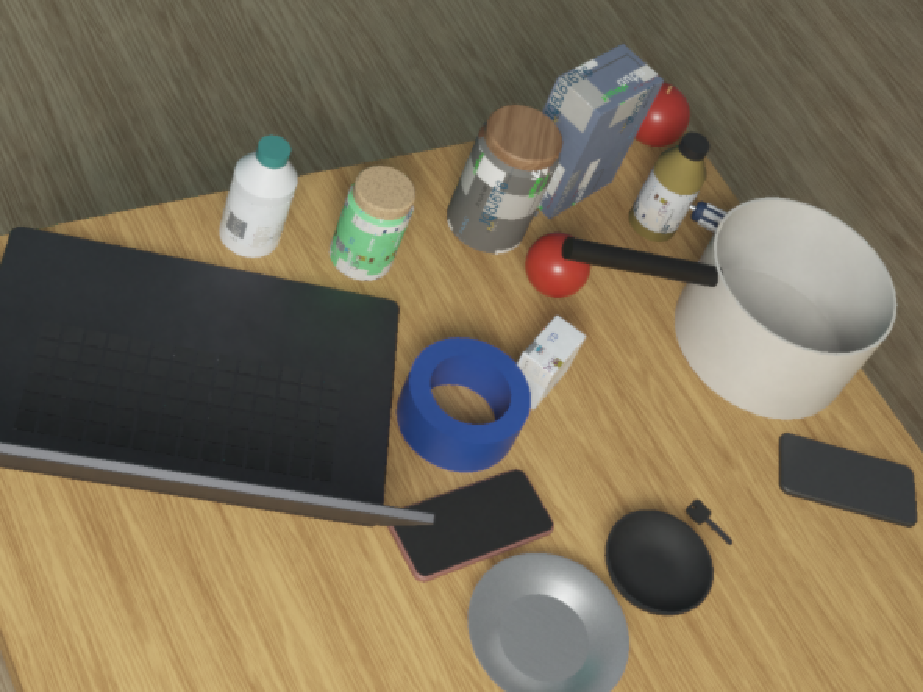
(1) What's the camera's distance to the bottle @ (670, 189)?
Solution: 1.66 metres.
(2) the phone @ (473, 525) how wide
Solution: 0.07 metres.
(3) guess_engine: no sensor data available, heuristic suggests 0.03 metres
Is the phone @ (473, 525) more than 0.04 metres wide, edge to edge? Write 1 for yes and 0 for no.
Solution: 1
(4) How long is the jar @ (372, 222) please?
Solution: 0.12 metres.
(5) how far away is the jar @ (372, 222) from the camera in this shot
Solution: 1.48 metres.
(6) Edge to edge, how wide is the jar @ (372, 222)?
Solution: 0.06 metres.
